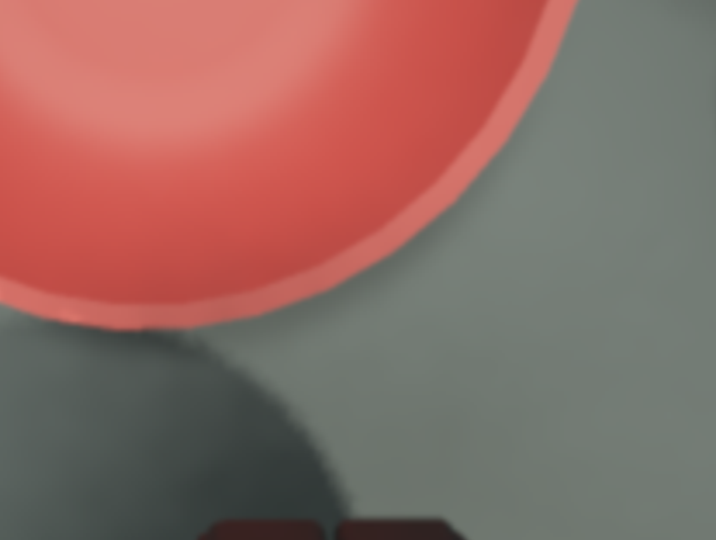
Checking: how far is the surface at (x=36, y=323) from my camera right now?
16.9 centimetres
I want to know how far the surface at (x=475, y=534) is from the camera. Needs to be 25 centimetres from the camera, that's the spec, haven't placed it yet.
17.8 centimetres
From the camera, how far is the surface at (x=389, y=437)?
17.5 centimetres
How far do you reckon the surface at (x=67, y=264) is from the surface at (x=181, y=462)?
4 centimetres
